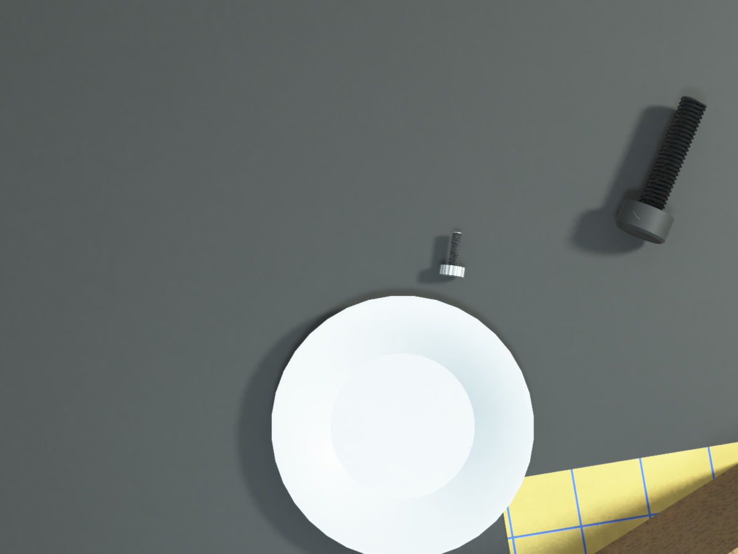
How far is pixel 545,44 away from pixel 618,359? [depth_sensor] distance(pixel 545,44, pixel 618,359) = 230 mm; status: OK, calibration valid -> 230 mm
